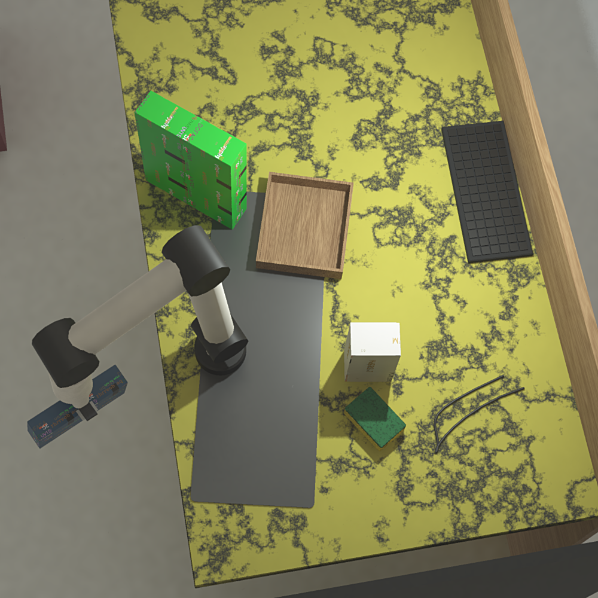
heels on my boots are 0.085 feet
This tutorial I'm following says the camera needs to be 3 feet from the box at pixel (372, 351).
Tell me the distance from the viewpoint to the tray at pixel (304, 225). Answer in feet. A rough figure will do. Somewhere near 8 feet.
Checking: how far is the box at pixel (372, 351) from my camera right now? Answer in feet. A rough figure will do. Approximately 7 feet.
